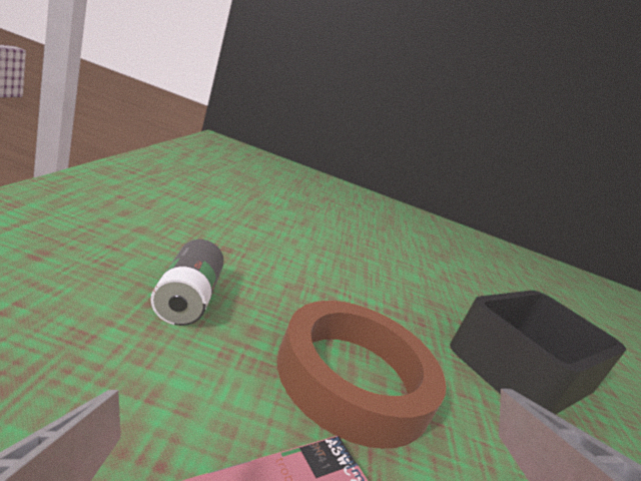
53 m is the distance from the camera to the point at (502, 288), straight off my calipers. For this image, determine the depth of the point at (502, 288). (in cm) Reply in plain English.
Roughly 53.1 centimetres. The 53 m figure must have the wrong number or unit.

